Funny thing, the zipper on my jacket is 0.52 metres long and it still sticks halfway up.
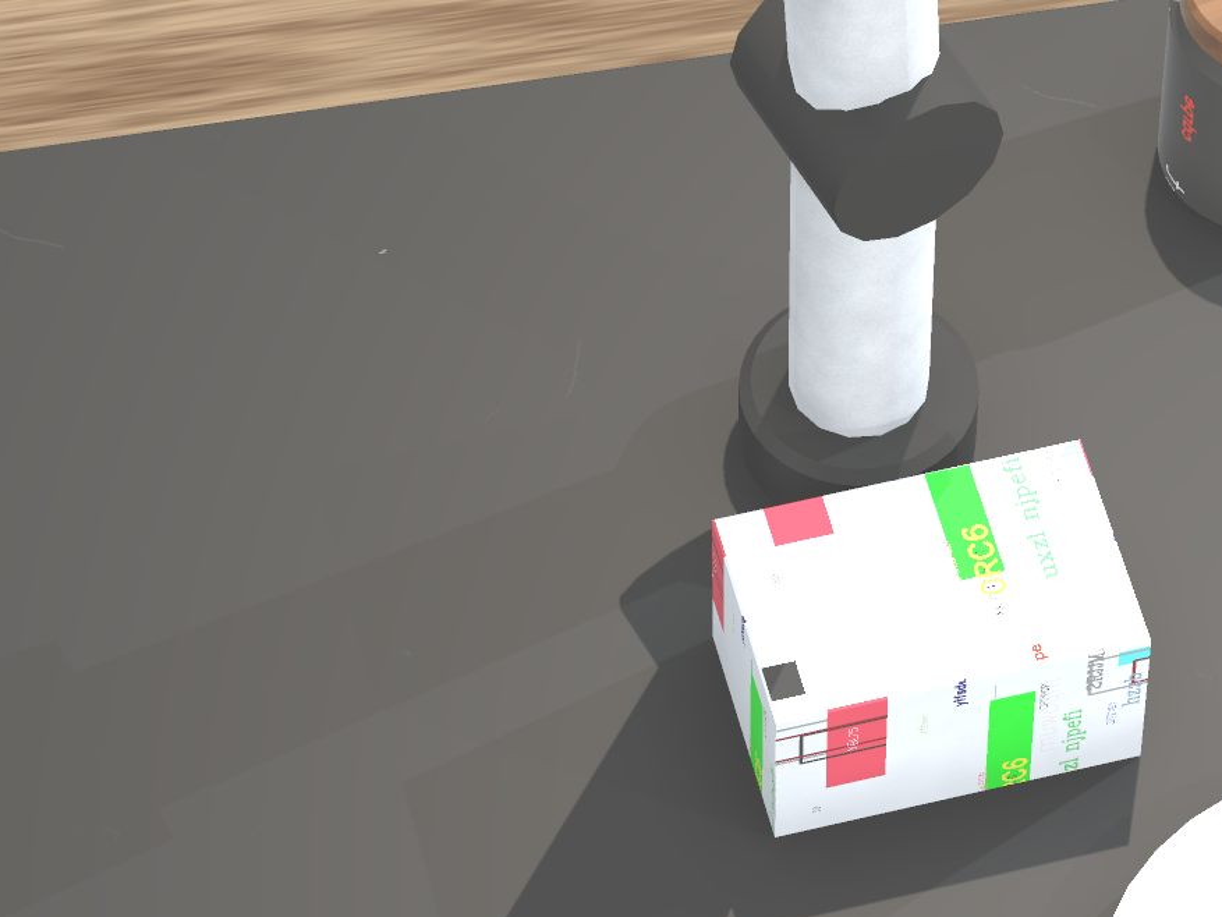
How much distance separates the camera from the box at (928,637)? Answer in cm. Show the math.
Physical span ≈ 13.7 cm
Opposite edges: (727, 682), (1132, 591)
Span in the image = √((1132 − 727)² + (682 − 591)²) = 415 px
Focal length ≈ 6750 px
Depth = focal length × physical span ÷ span in the image = 6750 × 13.7 ÷ 415 = 222.8 cm
